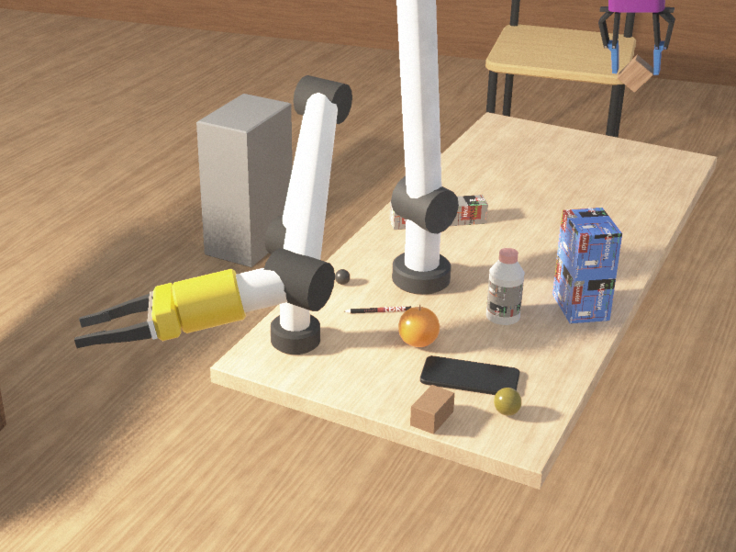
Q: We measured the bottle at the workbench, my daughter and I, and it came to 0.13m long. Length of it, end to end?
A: 0.13m
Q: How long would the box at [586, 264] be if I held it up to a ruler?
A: about 0.19m
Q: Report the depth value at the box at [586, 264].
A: about 1.81m
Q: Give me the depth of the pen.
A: about 1.88m
